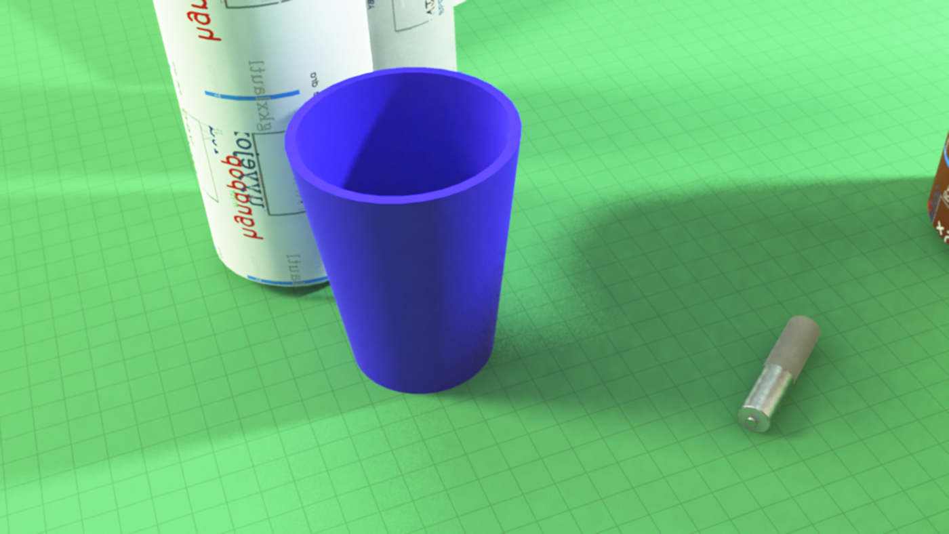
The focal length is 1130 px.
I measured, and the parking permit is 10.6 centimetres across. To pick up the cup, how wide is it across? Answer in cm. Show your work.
Depth ≈ 31.5 cm
Endpoints: (322, 259), (512, 195)
Size in the image = √((512 − 322)² + (259 − 195)²) = 200 px
Real size = depth × size in the image / focal length = 31.5 × 200 / 1130 = 5.6 cm
